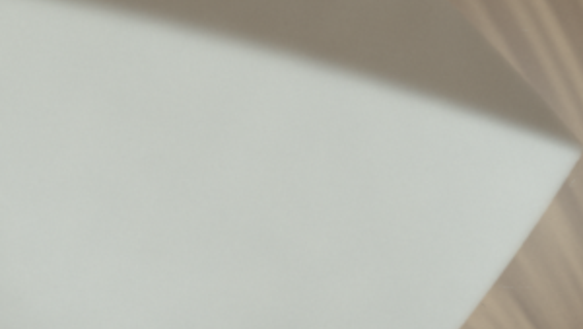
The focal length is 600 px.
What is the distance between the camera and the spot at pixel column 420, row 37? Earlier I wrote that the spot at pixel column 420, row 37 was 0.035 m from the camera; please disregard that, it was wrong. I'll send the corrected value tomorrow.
Roughly 0.043 m
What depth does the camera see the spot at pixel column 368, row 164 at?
Roughly 0.035 m
